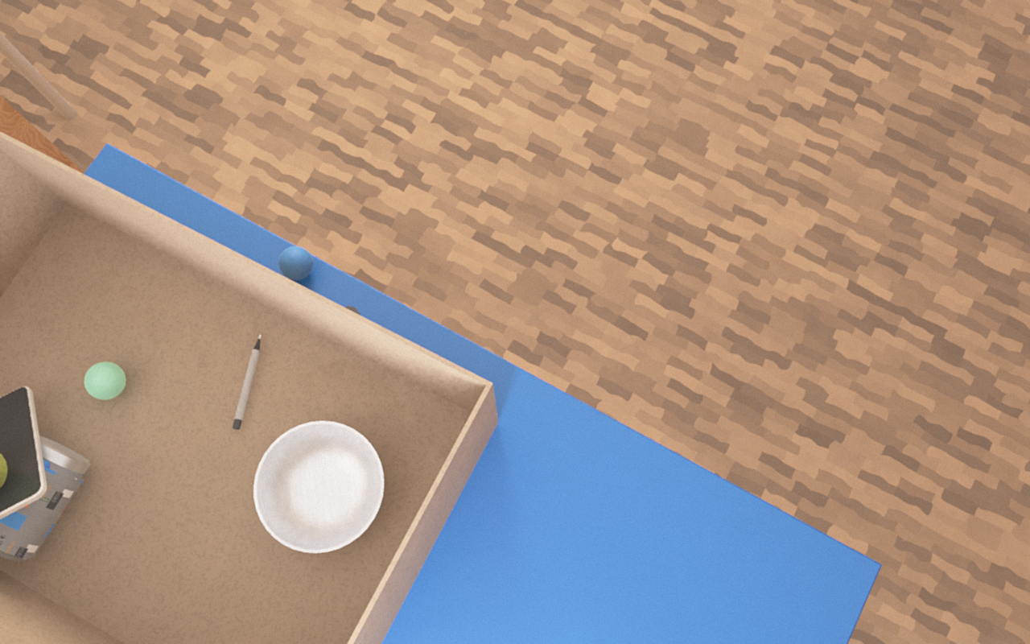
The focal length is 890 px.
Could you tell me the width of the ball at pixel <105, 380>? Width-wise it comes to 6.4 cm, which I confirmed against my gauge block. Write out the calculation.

True span ≈ 6.4 cm (given)
Answer: 6.4 cm
